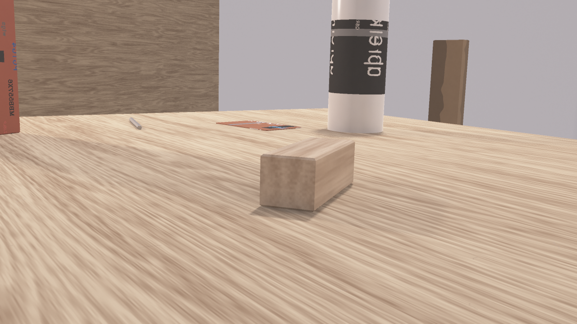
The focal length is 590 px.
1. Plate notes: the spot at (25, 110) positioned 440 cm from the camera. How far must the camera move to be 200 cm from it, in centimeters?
240 cm.
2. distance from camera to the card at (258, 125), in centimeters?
~75.7 cm.
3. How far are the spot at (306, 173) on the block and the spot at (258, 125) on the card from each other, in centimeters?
~43.6 cm.
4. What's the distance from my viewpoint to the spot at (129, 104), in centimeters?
~541.3 cm.
